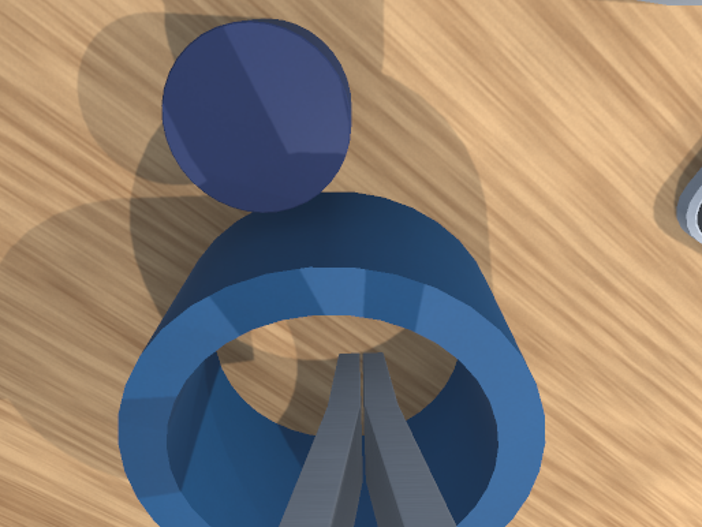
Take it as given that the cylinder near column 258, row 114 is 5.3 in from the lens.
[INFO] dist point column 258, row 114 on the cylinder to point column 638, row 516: 8.9 in.
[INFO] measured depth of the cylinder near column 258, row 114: 5.3 in.
